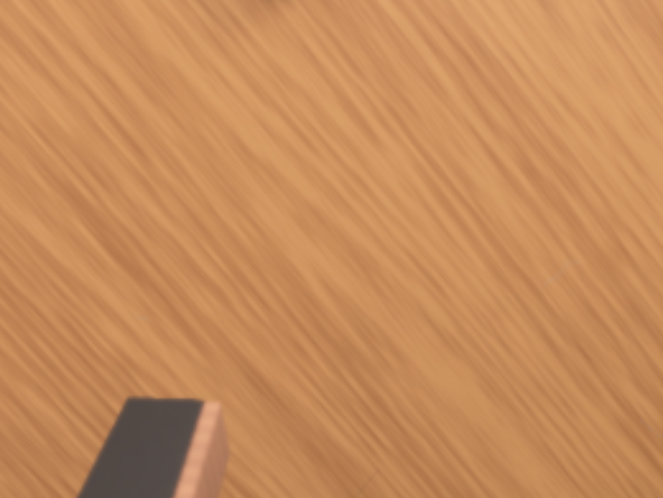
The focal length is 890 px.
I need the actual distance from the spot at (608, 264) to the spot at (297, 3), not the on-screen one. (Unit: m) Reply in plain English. About 0.151 metres, straight-line.
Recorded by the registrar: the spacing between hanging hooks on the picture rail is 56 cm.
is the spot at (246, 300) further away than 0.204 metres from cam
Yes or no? Yes
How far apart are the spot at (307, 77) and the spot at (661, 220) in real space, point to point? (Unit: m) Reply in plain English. The distance is about 0.144 metres.
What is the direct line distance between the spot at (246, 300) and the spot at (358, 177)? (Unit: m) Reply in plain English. 0.062 metres or so.
